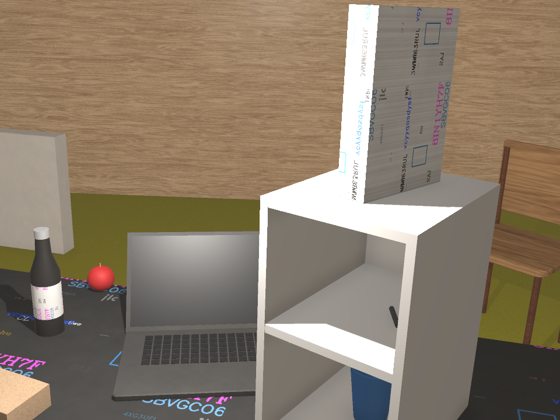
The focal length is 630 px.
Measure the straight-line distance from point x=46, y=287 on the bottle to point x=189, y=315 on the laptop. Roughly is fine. ~30 cm
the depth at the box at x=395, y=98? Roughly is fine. ~88 cm
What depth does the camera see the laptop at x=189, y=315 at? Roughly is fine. ~136 cm
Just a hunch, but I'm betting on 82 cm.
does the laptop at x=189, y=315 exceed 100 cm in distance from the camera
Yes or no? Yes
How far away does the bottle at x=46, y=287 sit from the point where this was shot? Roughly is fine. ~130 cm
